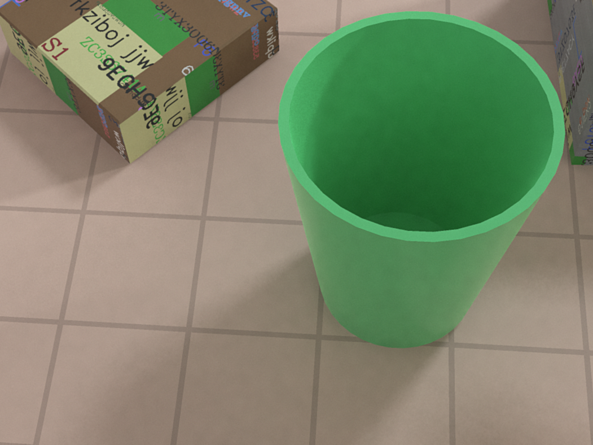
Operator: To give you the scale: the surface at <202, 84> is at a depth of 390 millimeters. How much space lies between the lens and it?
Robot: 390 millimeters
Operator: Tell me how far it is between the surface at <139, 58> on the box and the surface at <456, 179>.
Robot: 128 millimeters
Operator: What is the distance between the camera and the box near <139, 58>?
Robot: 381 millimeters
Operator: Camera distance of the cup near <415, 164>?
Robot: 350 millimeters
